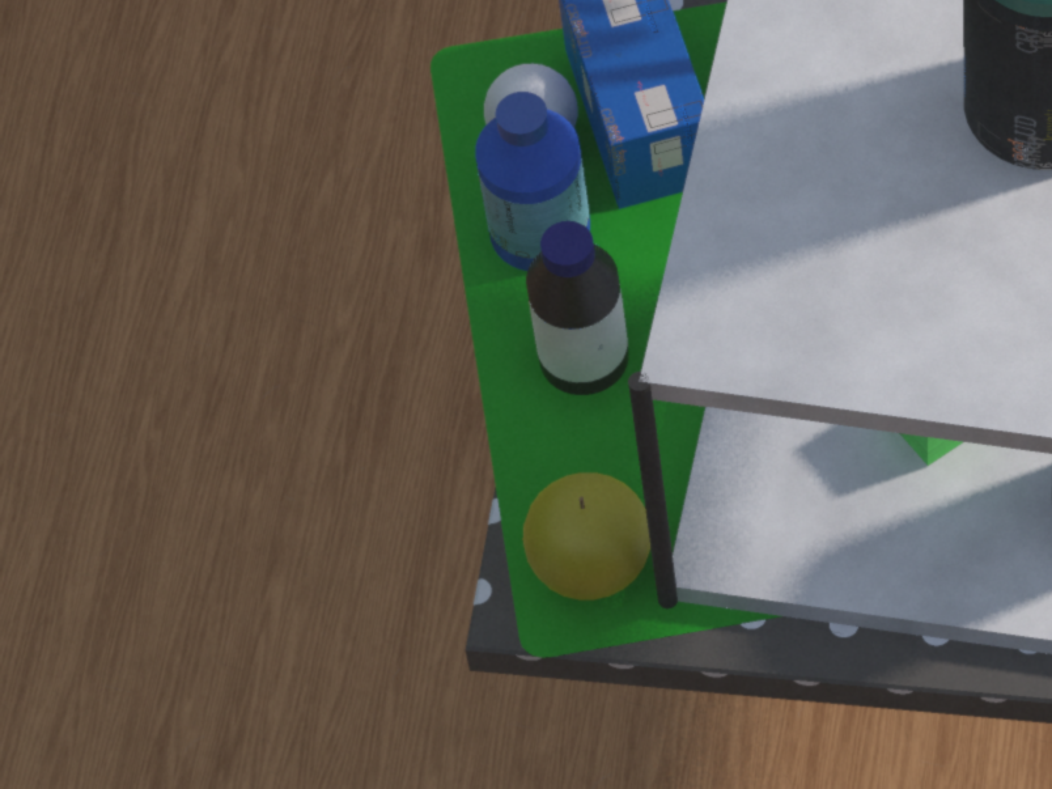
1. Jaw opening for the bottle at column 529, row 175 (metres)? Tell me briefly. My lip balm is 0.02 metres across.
I'd put it at 0.06 metres.
